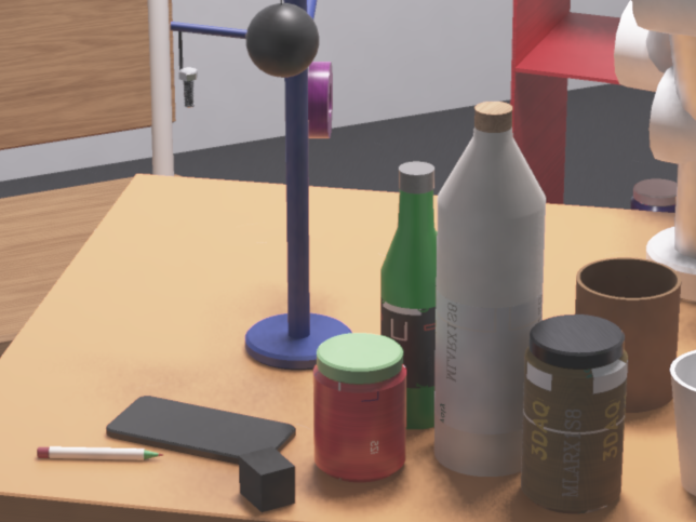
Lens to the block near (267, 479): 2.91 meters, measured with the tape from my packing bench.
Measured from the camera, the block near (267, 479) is 2.91 meters away.
